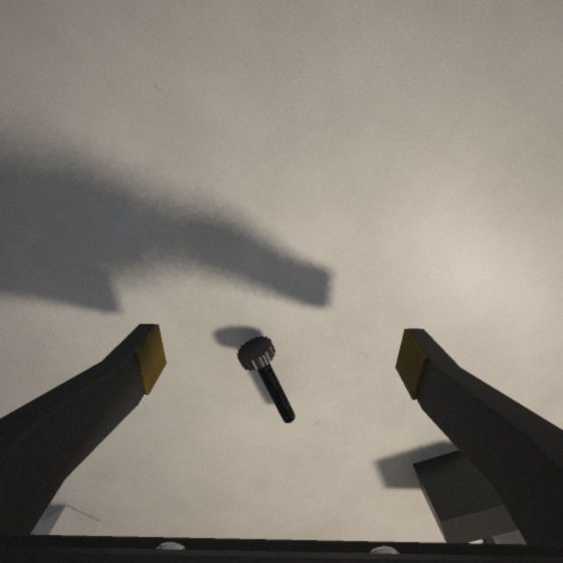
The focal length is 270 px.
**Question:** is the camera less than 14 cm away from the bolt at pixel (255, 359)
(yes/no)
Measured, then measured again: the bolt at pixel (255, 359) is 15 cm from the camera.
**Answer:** No.

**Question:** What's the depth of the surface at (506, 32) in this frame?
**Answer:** That's 11.5 cm.

